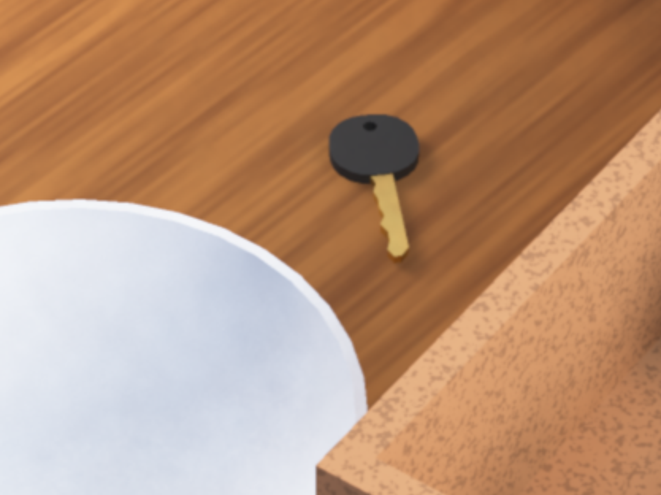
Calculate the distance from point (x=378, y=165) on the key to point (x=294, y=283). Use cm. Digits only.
10
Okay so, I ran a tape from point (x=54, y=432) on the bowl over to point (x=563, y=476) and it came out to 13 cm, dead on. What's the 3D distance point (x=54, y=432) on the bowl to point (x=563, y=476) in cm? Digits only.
13
